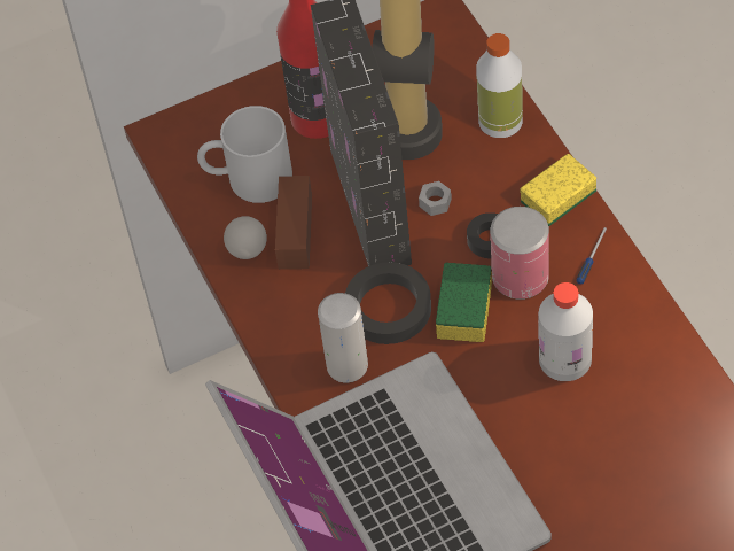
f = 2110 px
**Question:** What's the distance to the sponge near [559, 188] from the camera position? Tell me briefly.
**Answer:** 9.2 ft.

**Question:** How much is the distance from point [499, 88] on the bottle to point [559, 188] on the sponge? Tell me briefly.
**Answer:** They're about 0.5 ft apart.

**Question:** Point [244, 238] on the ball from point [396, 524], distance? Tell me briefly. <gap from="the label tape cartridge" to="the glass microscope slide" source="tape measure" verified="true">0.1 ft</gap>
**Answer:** Roughly 1.5 ft.

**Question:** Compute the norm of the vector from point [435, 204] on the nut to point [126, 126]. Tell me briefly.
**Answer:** Looks like 1.5 ft.

